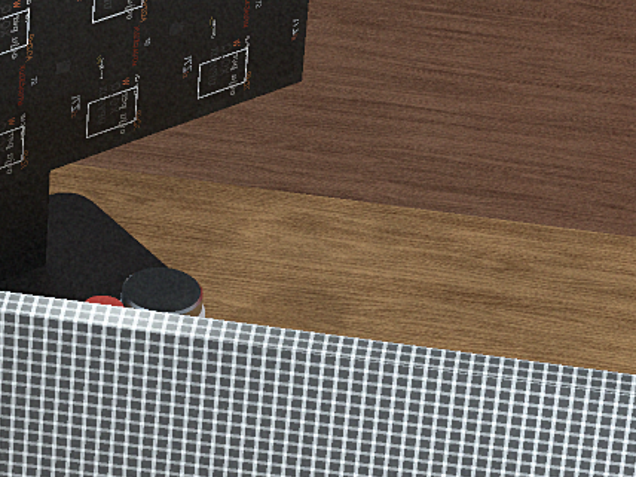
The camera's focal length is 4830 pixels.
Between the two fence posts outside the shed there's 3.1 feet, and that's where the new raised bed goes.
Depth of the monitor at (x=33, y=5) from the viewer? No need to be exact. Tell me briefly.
That's 12 feet.
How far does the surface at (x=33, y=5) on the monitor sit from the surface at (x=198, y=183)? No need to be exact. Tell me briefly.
It comes to 1 foot.
